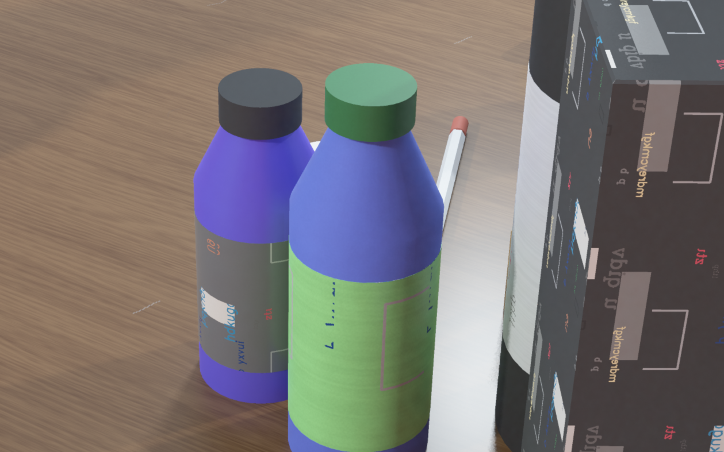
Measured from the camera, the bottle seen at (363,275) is 52.1 centimetres away.
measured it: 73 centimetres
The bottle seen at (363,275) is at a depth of 73 centimetres.
